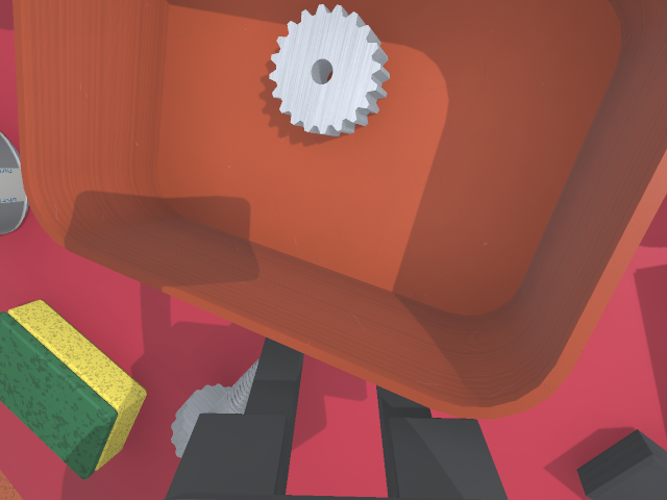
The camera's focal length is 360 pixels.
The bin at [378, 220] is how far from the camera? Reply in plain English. The depth is 14.2 centimeters.
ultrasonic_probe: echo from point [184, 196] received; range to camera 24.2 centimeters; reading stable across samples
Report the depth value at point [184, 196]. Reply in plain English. It's 24.2 centimeters away.
